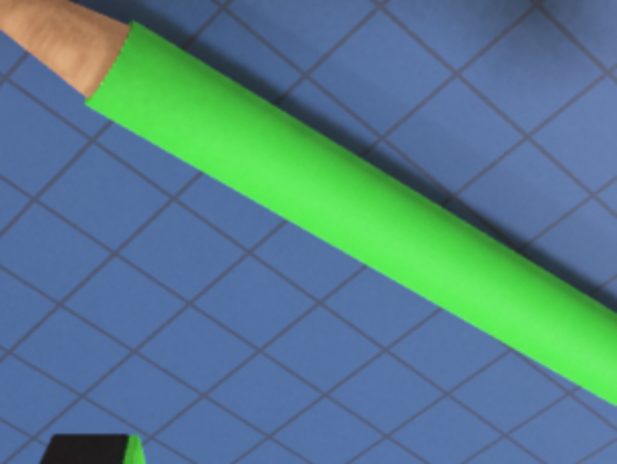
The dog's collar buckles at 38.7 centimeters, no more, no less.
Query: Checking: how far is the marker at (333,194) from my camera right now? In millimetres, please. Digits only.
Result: 169
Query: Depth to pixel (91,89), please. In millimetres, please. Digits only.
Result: 161
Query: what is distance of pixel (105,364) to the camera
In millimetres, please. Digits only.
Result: 210
